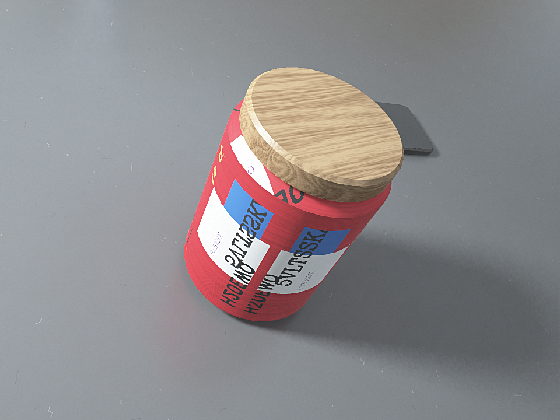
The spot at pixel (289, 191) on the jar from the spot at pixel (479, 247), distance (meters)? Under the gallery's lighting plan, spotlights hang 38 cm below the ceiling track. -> 0.27
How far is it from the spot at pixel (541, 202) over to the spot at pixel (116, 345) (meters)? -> 0.445
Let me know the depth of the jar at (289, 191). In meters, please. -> 0.214
